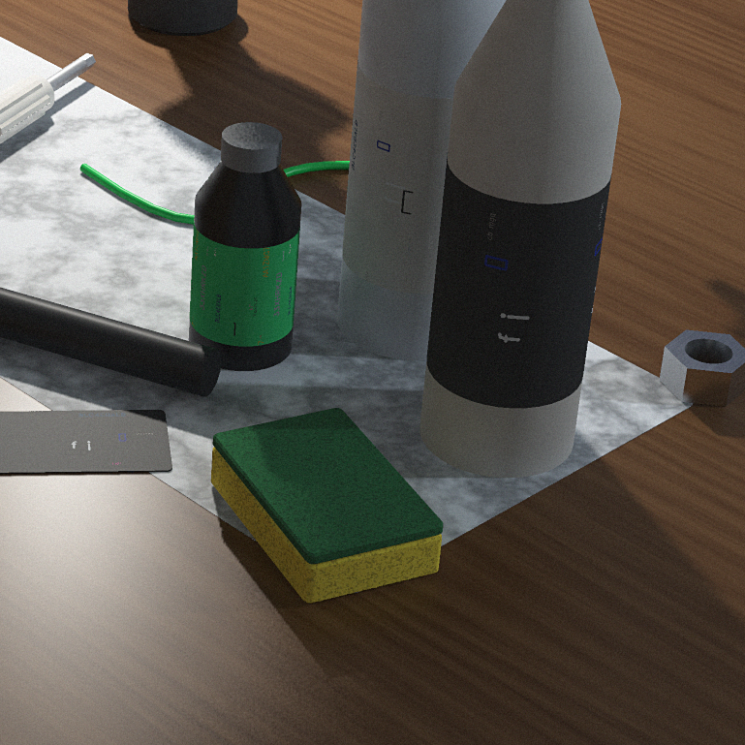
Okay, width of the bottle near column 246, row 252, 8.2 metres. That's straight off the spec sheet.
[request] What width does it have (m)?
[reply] About 0.052 metres, going by the photo. Is 8.2 metres a typo?
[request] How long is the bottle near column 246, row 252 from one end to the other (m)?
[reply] 0.128 metres
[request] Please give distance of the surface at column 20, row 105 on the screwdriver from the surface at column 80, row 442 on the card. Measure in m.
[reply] 0.334 metres
